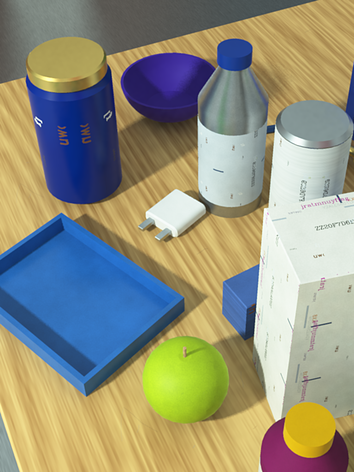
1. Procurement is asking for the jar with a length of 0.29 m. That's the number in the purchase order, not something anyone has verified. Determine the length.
0.16 m
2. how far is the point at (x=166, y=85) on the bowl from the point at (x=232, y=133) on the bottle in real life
0.243 m
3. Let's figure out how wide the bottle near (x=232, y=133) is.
0.062 m
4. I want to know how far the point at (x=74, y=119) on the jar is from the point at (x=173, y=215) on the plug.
0.131 m
